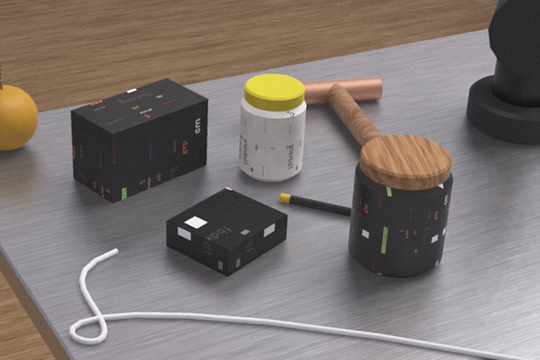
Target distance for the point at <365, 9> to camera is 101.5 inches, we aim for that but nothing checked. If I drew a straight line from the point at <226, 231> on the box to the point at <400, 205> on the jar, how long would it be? ~6.2 inches
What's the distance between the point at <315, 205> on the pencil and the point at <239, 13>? ~97 inches
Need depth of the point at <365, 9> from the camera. ~141.7 inches
